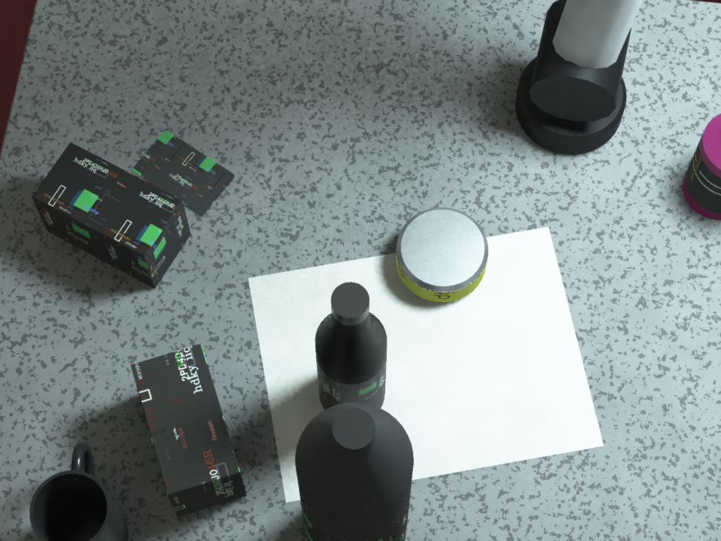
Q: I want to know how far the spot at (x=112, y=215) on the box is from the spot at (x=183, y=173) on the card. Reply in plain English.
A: The spot at (x=112, y=215) on the box and the spot at (x=183, y=173) on the card are 12.3 centimetres apart.
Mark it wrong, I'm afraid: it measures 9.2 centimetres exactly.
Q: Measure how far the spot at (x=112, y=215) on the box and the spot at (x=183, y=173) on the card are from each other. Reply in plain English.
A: Taking depth into account, the spot at (x=112, y=215) on the box and the spot at (x=183, y=173) on the card are 9.2 centimetres apart.
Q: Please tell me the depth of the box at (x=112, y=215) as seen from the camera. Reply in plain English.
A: Along the camera's viewing axis, the box at (x=112, y=215) is 105.3 centimetres out.
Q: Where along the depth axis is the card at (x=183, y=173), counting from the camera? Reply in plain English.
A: The card at (x=183, y=173) has a depth from the camera of 112.9 centimetres.
